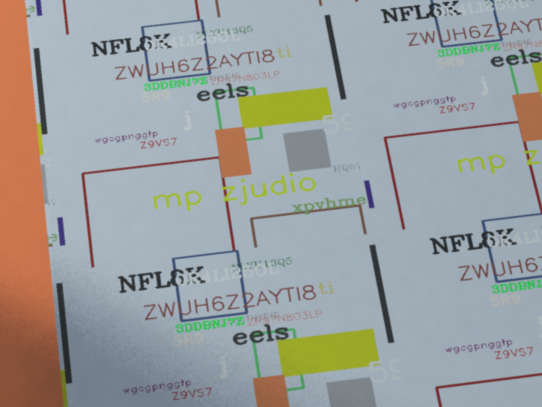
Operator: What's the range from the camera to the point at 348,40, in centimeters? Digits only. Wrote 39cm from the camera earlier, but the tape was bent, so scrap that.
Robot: 65.7
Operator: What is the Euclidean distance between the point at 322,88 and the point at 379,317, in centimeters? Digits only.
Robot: 7.3
